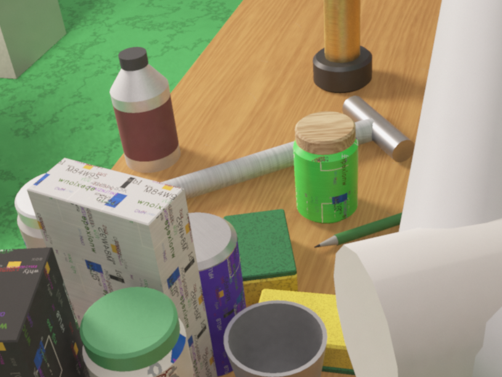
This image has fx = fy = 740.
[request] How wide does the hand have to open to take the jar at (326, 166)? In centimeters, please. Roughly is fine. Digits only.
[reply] 6
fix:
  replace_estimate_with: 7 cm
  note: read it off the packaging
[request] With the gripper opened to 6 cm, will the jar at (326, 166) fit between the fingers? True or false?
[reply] False
